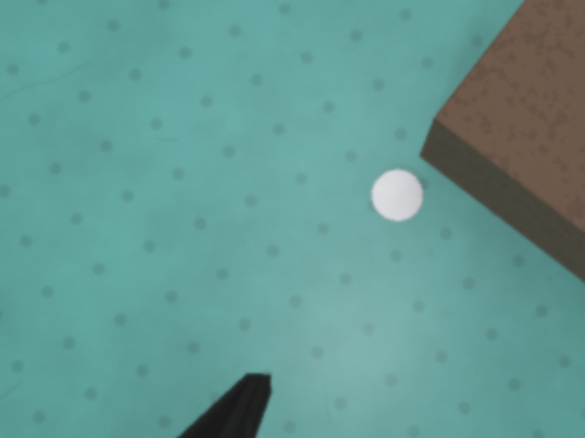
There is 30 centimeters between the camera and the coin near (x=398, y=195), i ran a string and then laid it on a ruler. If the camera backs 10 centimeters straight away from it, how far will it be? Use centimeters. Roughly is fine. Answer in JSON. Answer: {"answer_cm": 40}
